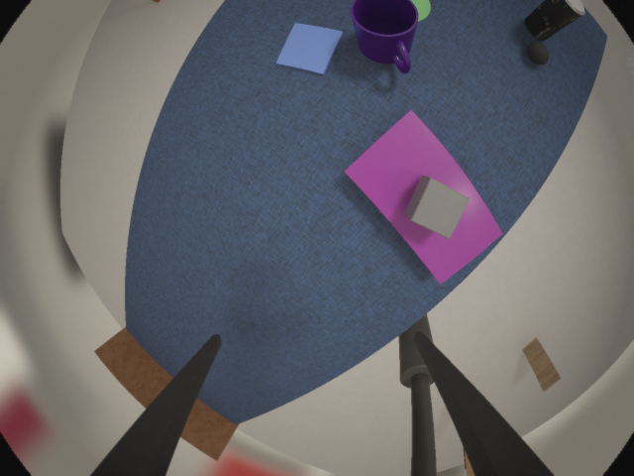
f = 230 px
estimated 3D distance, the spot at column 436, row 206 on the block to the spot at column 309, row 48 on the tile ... 30.6 cm
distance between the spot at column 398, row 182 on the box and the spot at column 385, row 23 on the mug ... 26.6 cm
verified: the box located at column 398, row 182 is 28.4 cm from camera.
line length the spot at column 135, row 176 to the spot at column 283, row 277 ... 213.3 cm
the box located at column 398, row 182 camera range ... 28.4 cm
